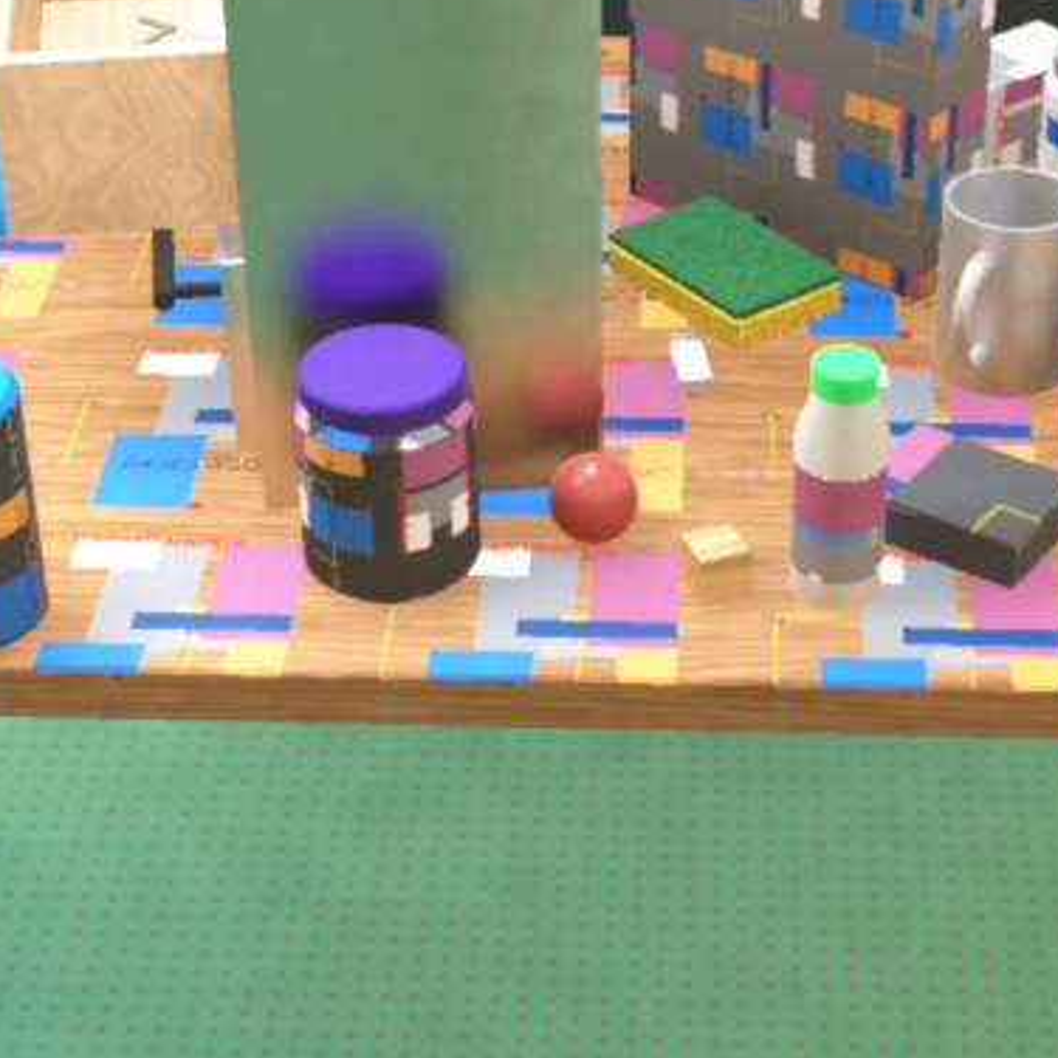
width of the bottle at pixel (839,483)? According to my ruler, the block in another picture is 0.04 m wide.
0.04 m
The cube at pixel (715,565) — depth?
1.27 m
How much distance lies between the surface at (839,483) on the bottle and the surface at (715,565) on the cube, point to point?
0.07 m
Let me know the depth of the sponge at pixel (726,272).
1.49 m
